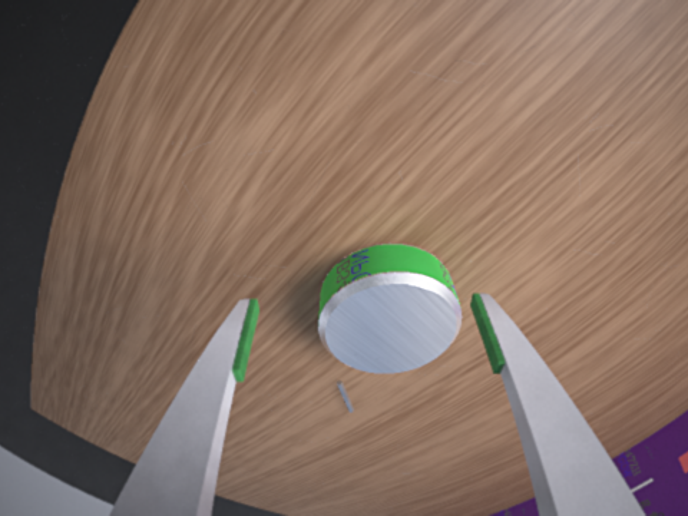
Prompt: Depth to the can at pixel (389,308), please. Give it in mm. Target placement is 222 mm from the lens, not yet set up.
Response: 204

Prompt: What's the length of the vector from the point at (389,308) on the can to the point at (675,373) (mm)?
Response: 425

